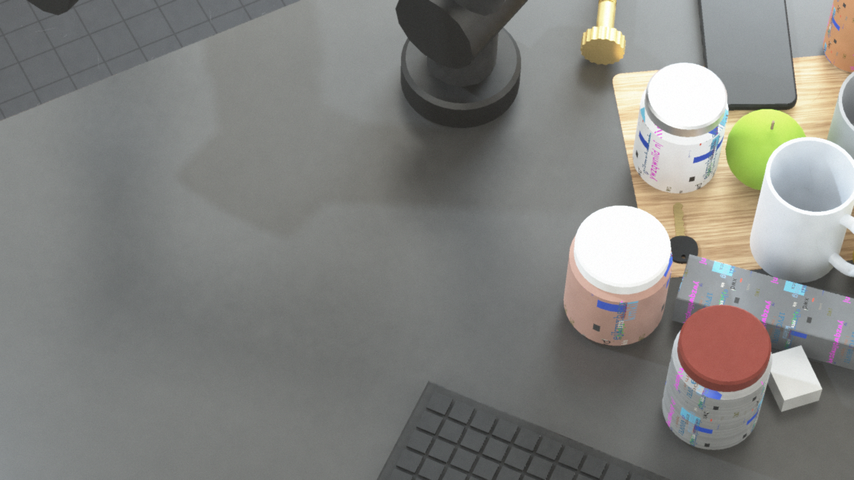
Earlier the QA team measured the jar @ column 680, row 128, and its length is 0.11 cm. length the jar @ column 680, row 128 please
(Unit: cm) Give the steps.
0.11 cm can't be right, so I'll go by the picture.
Depth ≈ 216.6 cm
Edges: (667, 191), (693, 64)
Size in pixels = √((693 - 667)² + (191 - 64)²) = 130 px
Focal length ≈ 2600 px
Actual size = depth · size in pixels / focal length = 216.6 · 130 / 2600 = 10.8 cm
